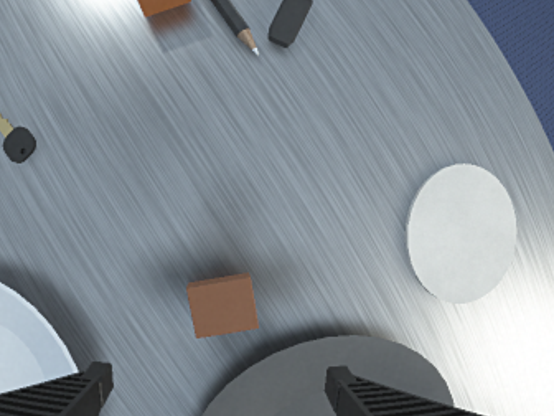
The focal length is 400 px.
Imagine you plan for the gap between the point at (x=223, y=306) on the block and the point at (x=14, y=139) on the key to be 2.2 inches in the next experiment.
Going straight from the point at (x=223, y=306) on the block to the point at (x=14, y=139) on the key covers 6.1 inches.
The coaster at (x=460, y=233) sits 9.1 inches from the camera.
